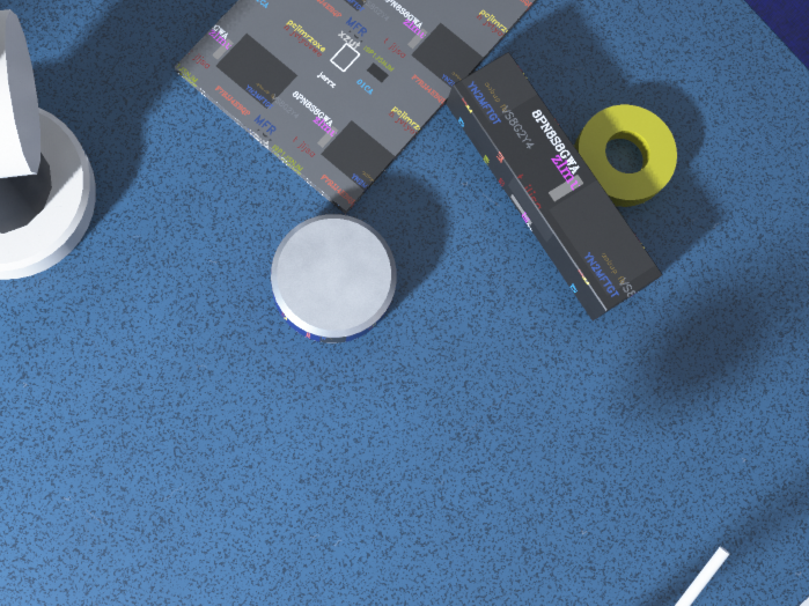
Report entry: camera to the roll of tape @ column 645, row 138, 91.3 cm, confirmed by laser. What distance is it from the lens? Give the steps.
Distance from the camera ≈ 91.3 cm (your figure)
So the depth is 91.3 cm.
